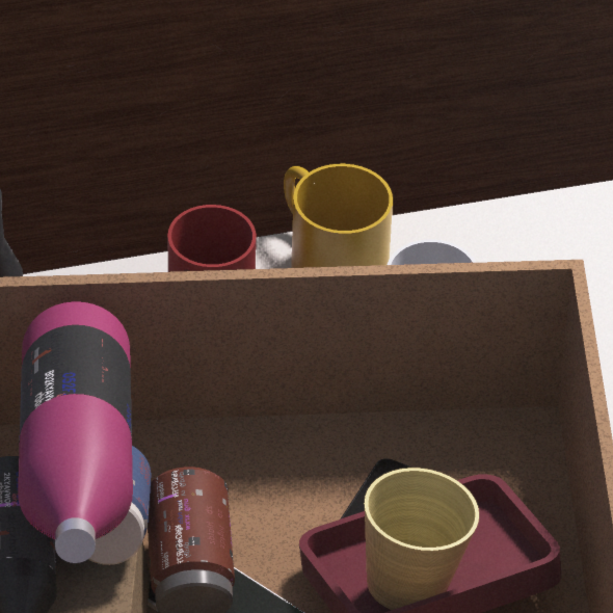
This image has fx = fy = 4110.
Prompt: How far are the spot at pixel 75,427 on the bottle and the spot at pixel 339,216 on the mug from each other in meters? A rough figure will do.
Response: 0.5 metres

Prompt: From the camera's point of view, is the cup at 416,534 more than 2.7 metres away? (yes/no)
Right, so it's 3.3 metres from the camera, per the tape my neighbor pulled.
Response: yes

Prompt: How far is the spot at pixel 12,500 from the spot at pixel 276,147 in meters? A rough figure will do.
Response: 0.8 metres

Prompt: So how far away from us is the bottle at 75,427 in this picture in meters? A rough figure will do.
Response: 3.1 metres

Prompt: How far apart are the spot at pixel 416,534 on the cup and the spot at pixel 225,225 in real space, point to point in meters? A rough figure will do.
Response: 0.4 metres

